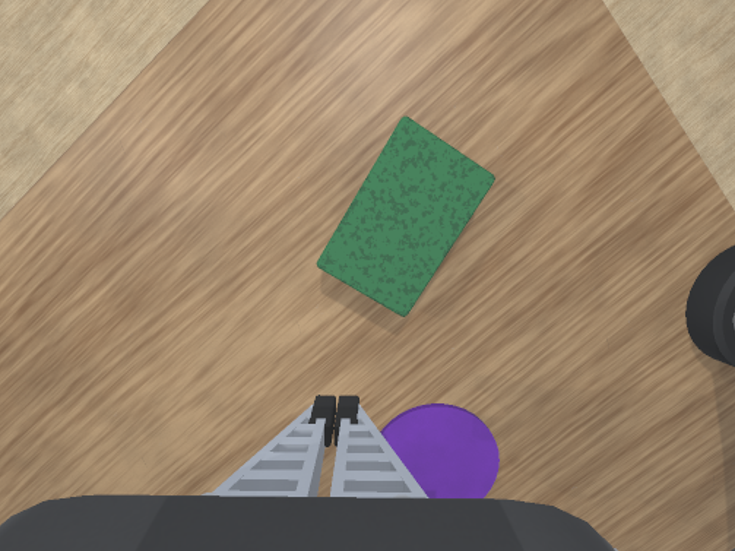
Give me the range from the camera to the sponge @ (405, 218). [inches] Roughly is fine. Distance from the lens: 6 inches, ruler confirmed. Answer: 6 inches.
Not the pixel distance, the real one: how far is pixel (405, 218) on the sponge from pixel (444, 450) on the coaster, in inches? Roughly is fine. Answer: 6 inches.
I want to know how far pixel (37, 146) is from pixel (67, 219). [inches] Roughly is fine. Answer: 31 inches.
